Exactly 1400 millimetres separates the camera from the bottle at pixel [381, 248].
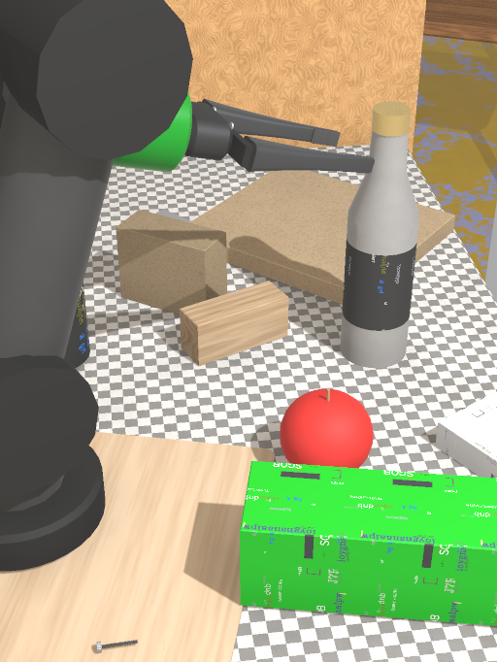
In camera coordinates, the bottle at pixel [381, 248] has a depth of 1400 millimetres.
